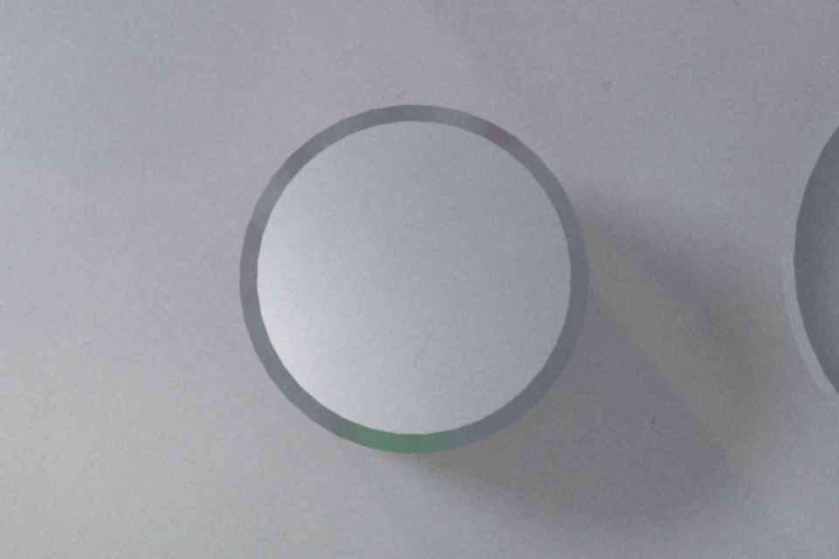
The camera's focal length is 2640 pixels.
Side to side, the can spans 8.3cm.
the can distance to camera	62.7cm
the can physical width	8.3cm
